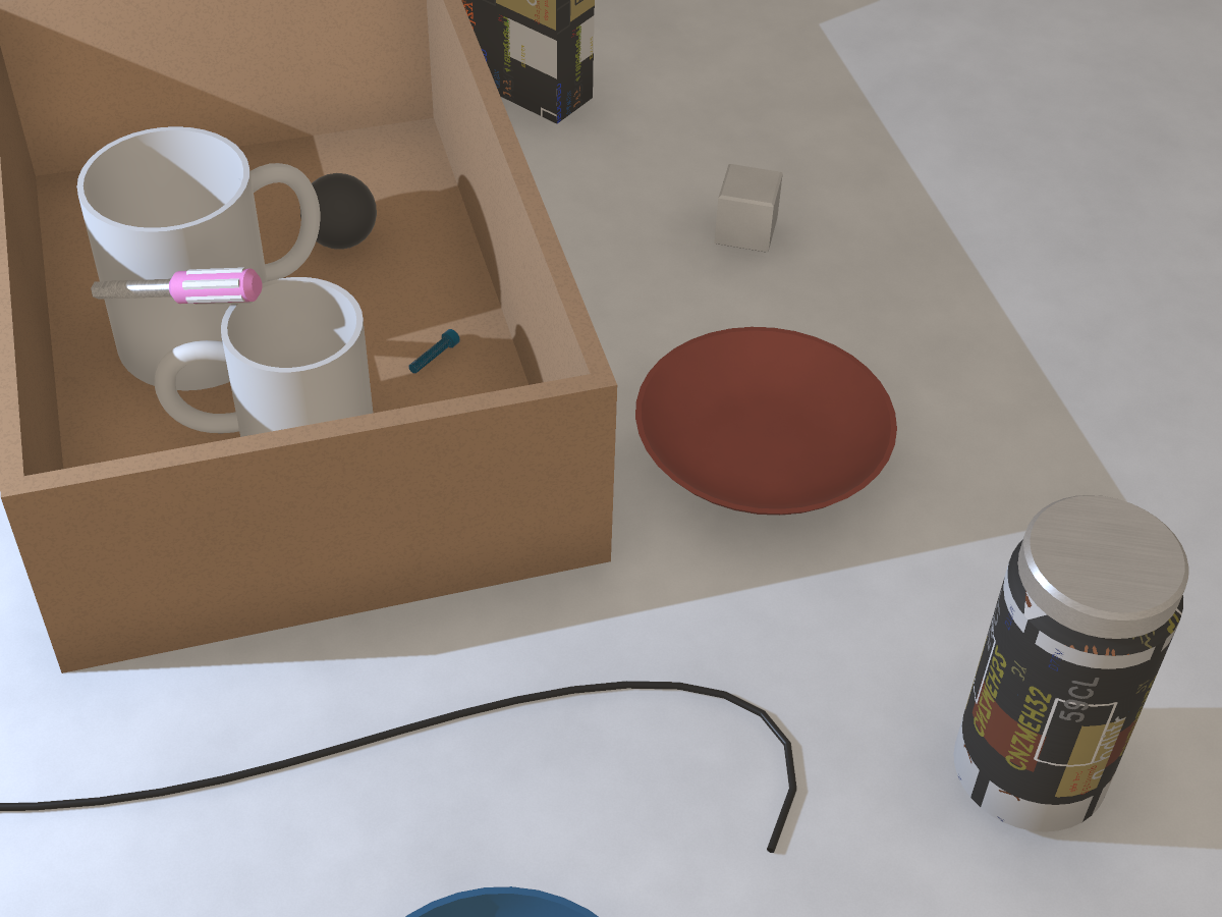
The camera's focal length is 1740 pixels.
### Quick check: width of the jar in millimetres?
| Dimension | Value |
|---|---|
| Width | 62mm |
62

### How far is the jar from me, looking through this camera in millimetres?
627

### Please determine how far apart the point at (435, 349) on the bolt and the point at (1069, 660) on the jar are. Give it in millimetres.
386

